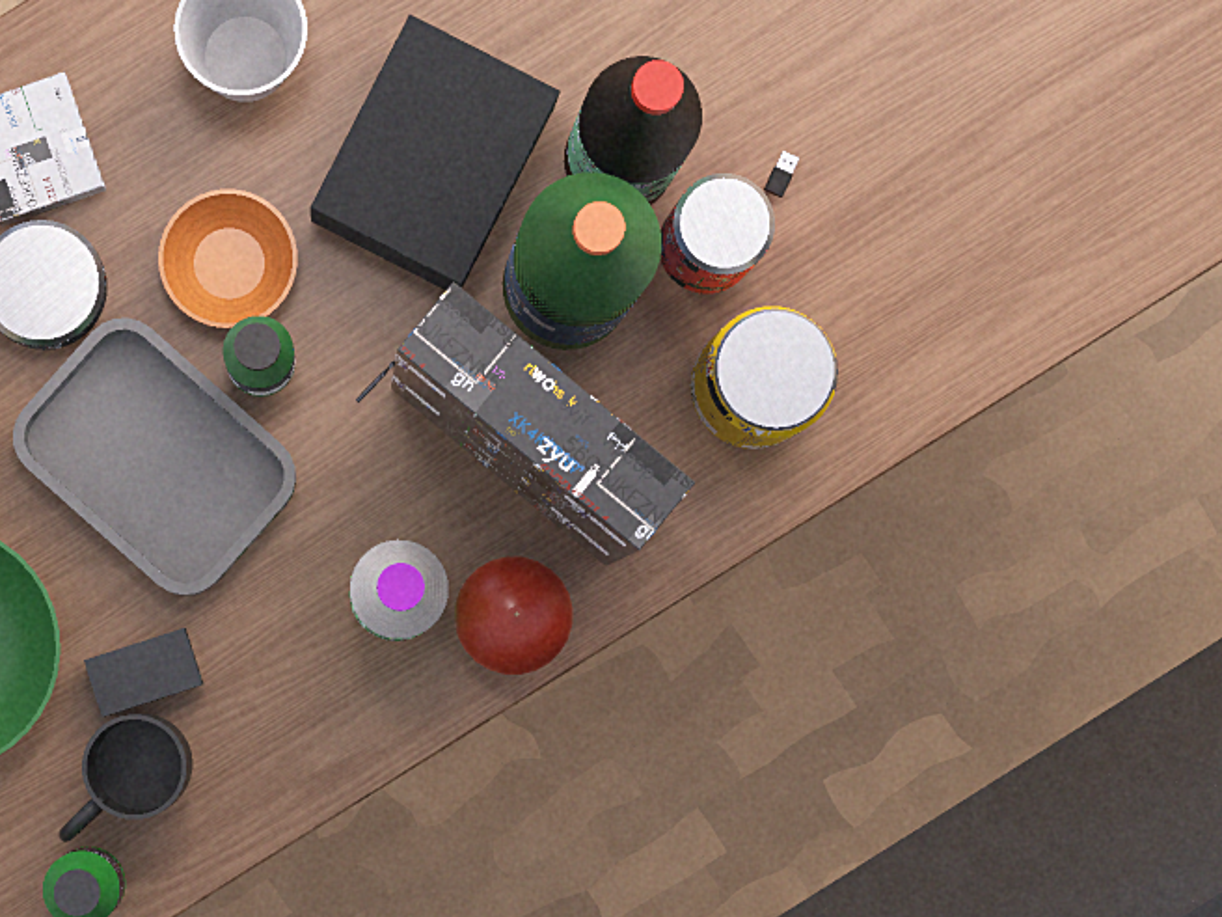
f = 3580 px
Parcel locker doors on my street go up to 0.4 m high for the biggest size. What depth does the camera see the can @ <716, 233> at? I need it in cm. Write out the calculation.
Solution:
Real size ~ 6.4 cm
Endpoints: (679, 197), (749, 267)
Size in pixels = sqrt((749 - 679)**2 + (267 - 197)**2) = 99 px
Depth = focal length * real size / size in pixels = 3580 * 6.4 / 99 = 231.4 cm
